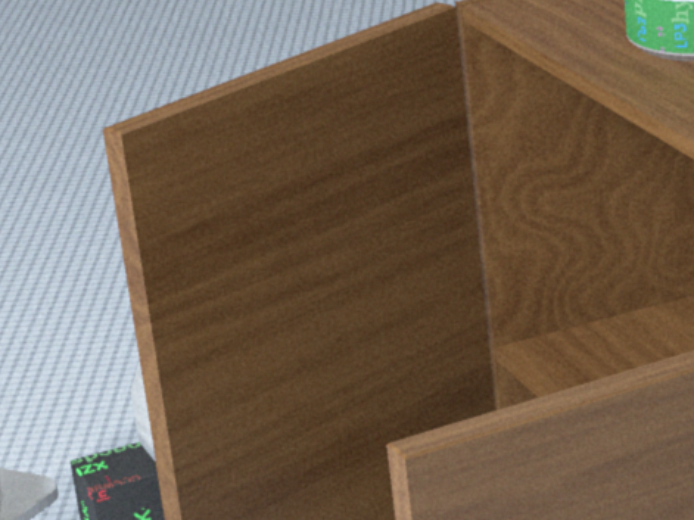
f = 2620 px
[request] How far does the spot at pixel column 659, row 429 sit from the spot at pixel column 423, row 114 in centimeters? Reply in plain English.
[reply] roughly 45.6 cm
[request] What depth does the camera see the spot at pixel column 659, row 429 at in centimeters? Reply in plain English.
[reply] Roughly 90.2 cm.
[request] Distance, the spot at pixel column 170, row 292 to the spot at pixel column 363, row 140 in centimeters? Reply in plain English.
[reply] About 13.5 cm.
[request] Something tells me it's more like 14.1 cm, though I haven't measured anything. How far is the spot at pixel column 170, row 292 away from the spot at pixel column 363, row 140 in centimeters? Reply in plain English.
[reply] About 13.5 cm.
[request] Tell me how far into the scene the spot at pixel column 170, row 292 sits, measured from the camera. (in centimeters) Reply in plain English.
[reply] Close to 124.4 cm.
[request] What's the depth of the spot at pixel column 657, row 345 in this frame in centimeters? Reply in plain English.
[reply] Roughly 137.9 cm.
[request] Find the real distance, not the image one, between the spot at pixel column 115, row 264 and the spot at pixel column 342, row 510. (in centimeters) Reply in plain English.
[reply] It's about 79.8 cm.
